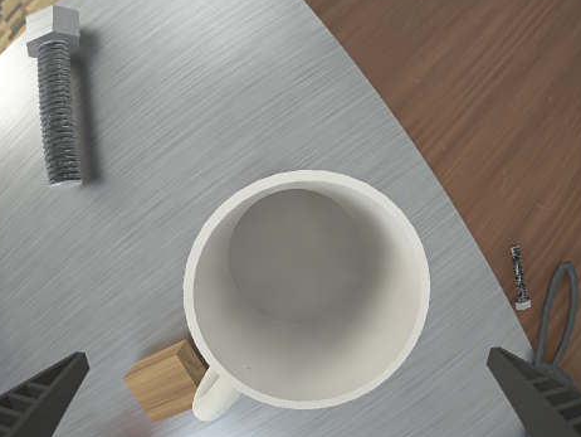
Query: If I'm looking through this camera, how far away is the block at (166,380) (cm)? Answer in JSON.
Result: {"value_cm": 17.5}
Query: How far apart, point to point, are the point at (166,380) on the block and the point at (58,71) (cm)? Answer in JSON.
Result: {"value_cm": 17.1}
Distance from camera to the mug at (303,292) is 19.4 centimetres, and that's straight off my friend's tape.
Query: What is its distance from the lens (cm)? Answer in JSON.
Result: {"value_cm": 19.4}
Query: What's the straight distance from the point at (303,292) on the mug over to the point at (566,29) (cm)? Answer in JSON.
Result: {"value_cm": 25.3}
